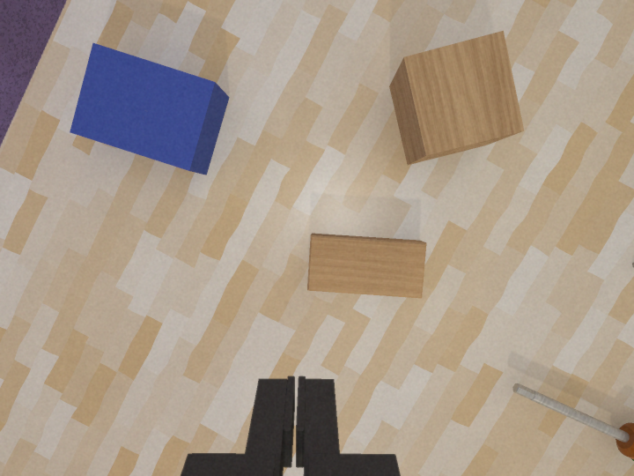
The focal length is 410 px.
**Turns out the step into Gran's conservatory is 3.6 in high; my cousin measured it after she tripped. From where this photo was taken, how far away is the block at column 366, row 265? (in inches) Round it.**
8 in

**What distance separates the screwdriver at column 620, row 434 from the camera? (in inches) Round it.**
9 in

